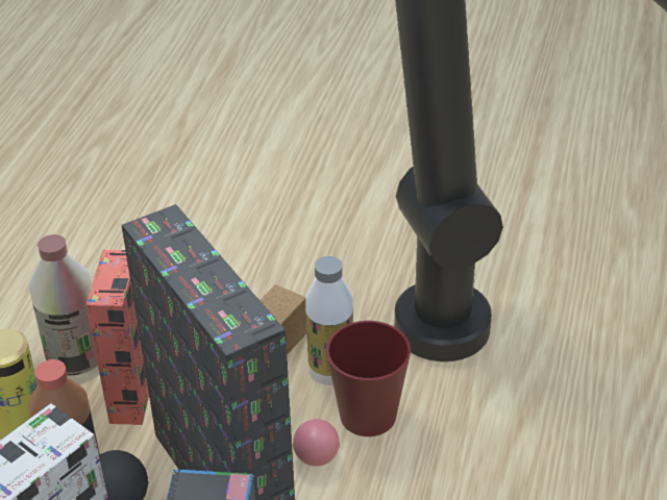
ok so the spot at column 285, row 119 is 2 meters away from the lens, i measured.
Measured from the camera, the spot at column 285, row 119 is 2 meters away.
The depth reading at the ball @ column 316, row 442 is 1.4 meters.
